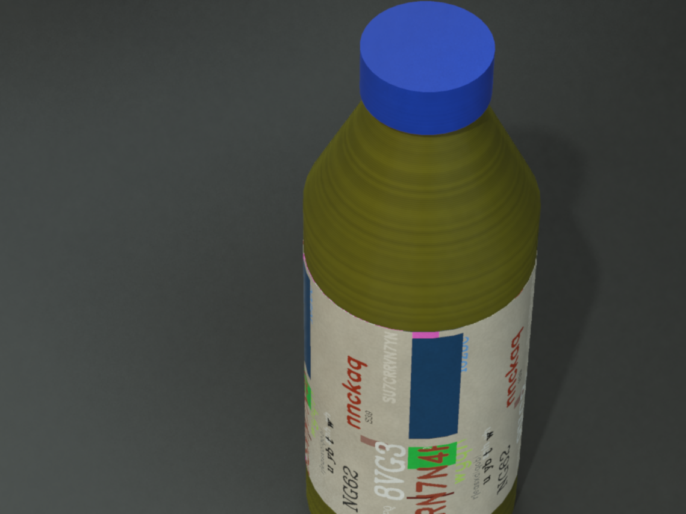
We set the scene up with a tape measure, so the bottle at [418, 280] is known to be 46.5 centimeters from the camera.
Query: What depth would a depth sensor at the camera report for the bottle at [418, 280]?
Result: 46.5 centimeters, as you mentioned.
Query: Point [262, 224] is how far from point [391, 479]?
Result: 10.8 centimeters
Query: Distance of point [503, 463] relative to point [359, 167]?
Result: 8.5 centimeters
